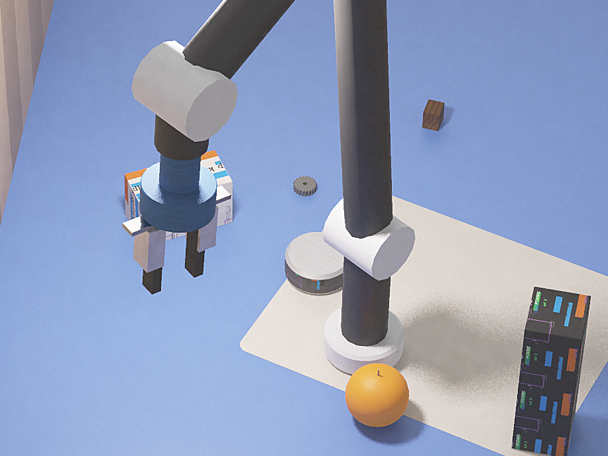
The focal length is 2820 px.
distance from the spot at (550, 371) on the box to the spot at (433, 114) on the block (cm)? Approximately 59 cm.
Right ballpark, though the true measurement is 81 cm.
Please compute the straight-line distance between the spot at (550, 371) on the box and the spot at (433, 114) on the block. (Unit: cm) 81 cm.
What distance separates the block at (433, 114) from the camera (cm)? Approximately 516 cm.
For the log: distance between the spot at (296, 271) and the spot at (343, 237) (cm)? Approximately 30 cm.
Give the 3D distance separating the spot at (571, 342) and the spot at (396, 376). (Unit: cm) Approximately 34 cm.
